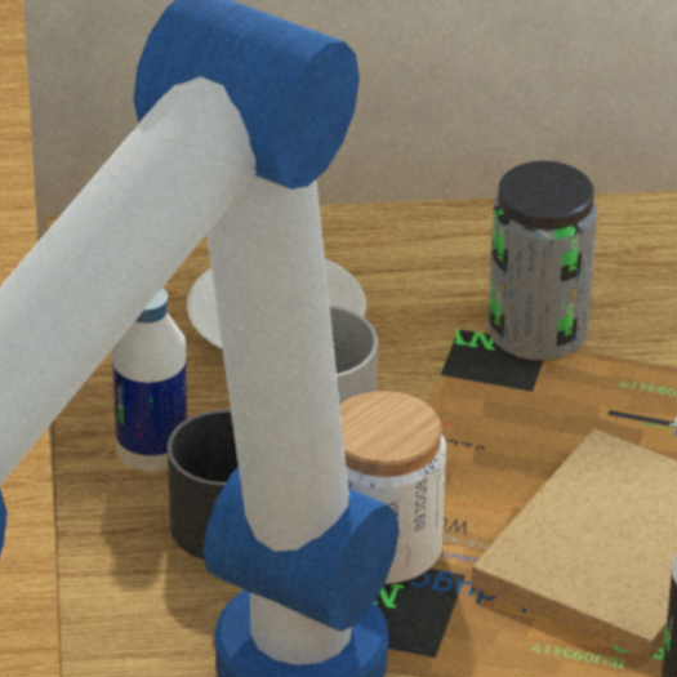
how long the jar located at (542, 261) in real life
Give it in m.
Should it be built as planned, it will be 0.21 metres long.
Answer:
0.16 m
